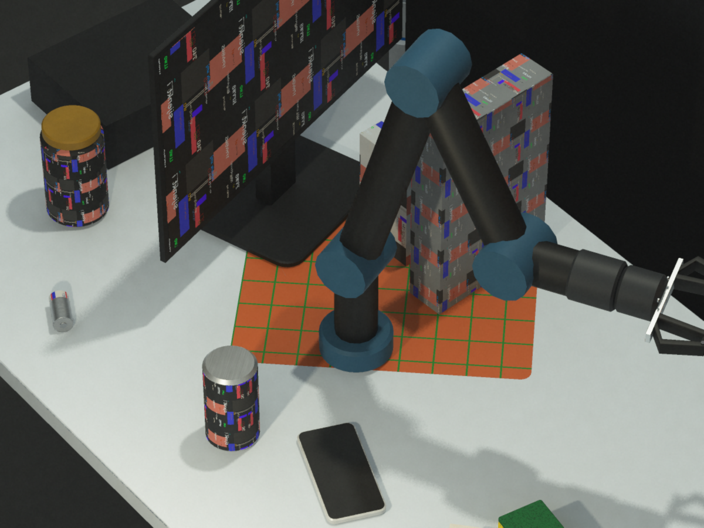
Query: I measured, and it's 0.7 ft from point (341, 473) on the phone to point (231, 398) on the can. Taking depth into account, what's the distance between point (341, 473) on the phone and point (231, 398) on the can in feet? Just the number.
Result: 0.7
